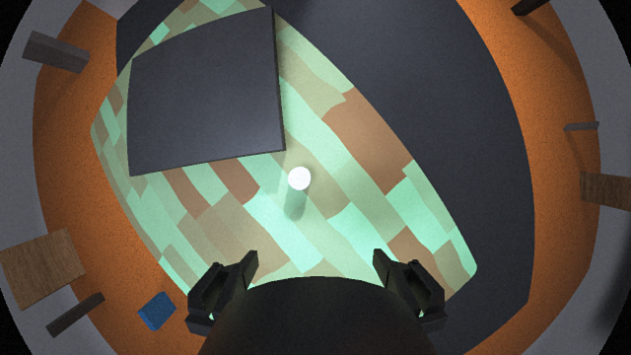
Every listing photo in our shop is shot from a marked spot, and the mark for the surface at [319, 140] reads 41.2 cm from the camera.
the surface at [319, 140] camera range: 41.2 cm
